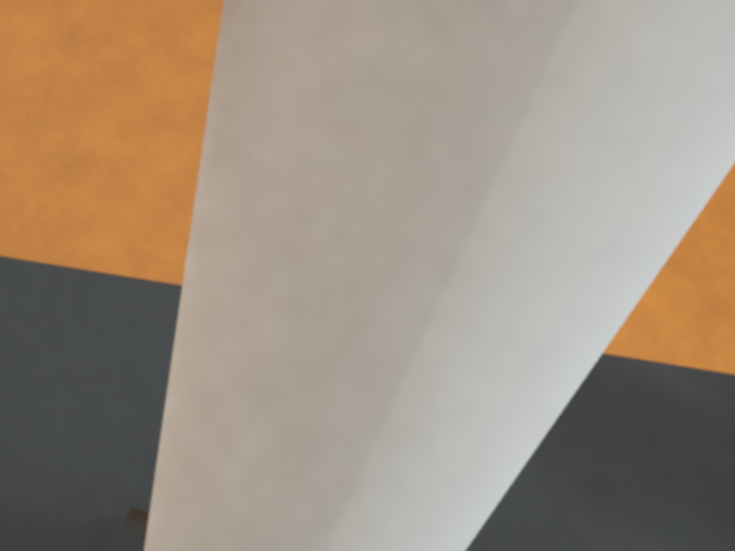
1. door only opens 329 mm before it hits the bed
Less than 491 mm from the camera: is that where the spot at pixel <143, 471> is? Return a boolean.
False
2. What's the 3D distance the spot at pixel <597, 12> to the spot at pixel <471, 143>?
~26 mm
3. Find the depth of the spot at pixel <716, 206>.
Looks like 1849 mm.
